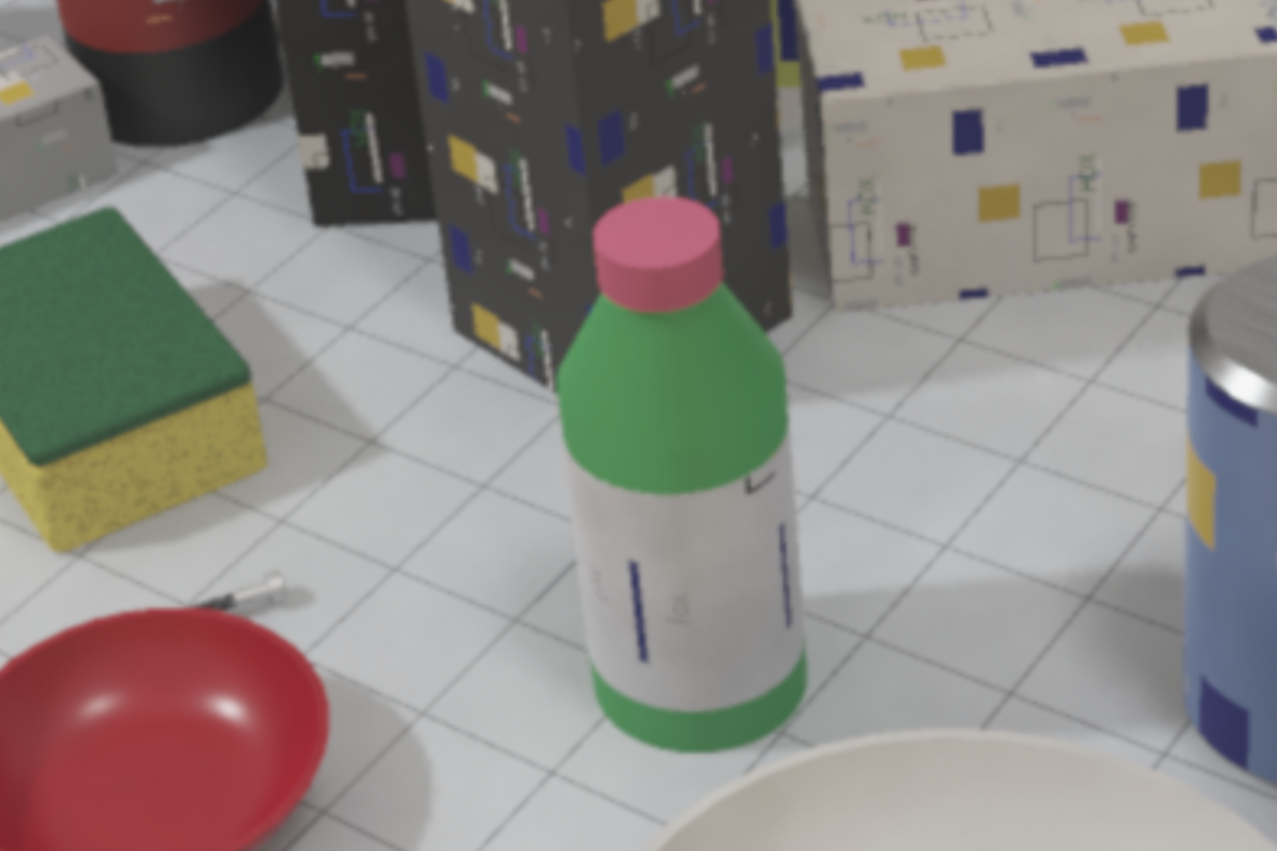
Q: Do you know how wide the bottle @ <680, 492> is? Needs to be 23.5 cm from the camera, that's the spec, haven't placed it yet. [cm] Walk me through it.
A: Depth ≈ 74.5 cm
Opposite edges: (569, 485), (792, 465)
Apparent size = √((792 − 569)² + (485 − 465)²) = 224 px
Focal length ≈ 3010 px
Real size = depth × apparent size / focal length = 74.5 × 224 / 3010 = 5.5 cm
